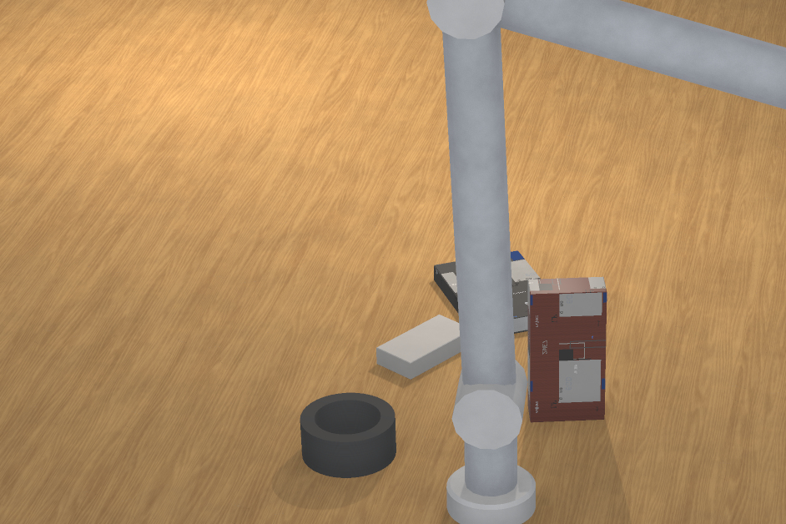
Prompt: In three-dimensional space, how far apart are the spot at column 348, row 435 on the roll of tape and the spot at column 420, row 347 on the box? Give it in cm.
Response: 25 centimetres

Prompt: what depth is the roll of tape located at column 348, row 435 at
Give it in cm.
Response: 262 centimetres

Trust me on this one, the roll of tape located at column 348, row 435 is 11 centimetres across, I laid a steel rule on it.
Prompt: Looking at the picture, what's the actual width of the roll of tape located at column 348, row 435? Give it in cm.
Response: 11 centimetres

